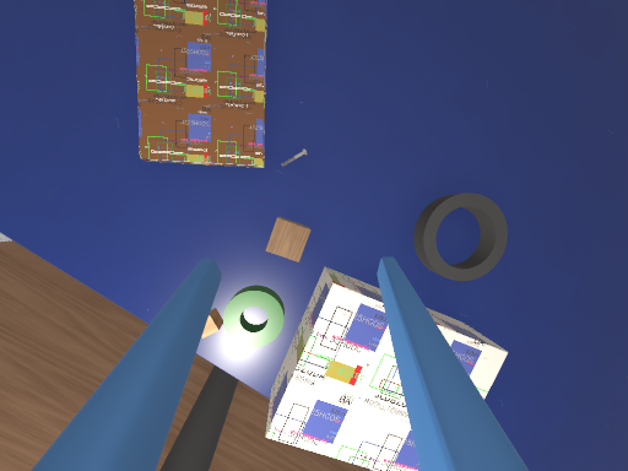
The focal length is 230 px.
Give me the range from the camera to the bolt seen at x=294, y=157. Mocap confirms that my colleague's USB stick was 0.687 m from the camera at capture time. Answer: 0.271 m.
